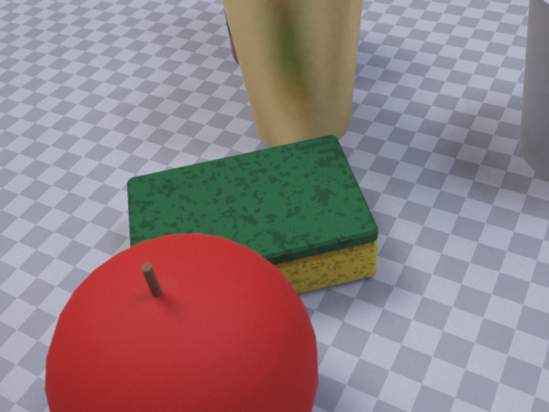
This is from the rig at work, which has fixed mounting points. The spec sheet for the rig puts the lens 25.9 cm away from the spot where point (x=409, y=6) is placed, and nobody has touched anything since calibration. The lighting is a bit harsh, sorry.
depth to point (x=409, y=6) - 25.9 cm.
